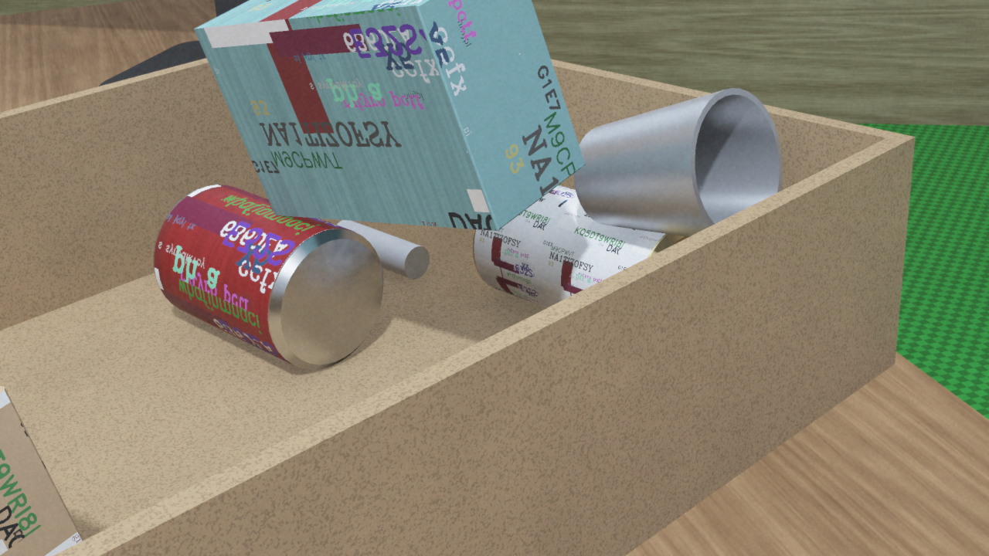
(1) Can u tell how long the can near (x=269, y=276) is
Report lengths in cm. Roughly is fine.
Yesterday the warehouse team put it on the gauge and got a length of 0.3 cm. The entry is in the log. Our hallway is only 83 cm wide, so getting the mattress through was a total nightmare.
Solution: I think there's been a mix-up: it looks like 13 cm, not 0.3 cm.
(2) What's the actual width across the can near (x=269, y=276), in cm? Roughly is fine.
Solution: 7 cm or so.
